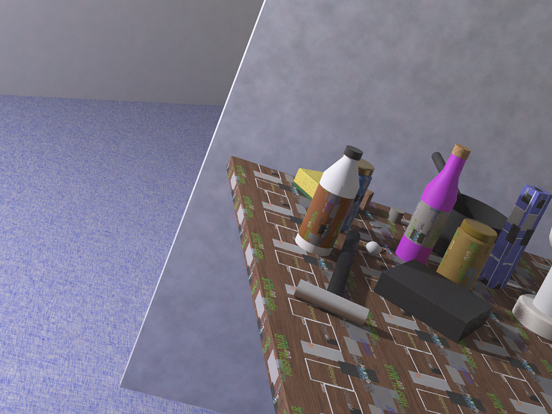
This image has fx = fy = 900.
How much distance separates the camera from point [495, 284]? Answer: 1.68 m or so.
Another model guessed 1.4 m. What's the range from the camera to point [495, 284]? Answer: Maybe 1.68 m.
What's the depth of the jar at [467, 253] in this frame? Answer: 1.58 m.
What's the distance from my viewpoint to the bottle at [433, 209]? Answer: The camera is 1.6 m from the bottle at [433, 209].
